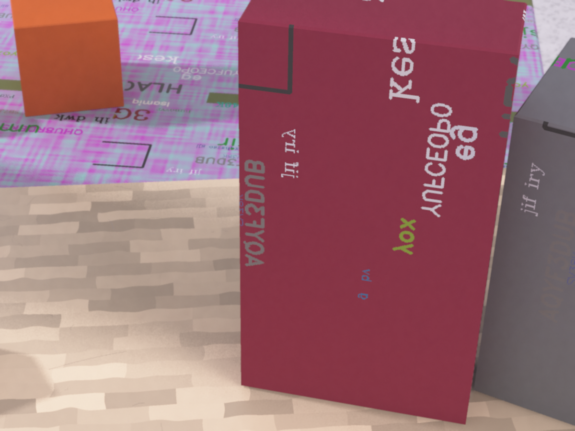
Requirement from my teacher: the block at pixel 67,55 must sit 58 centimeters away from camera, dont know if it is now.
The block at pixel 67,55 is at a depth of 64.1 centimeters.
